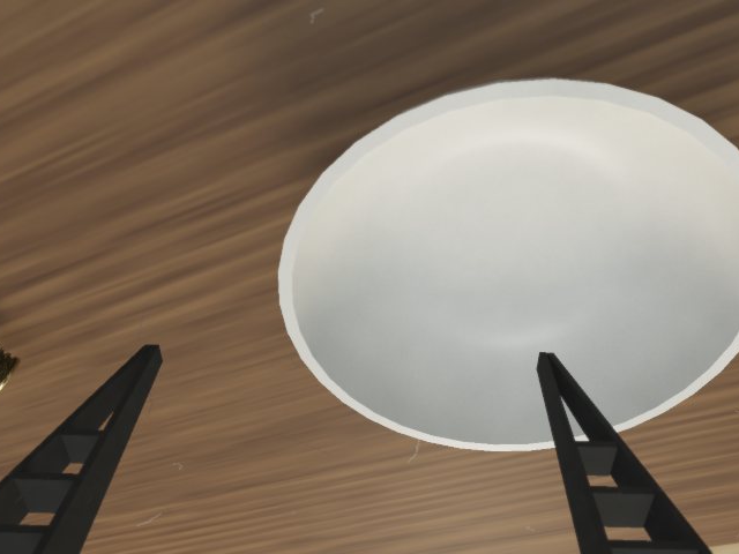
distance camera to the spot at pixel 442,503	246 millimeters
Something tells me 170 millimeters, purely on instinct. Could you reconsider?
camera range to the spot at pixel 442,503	246 millimeters
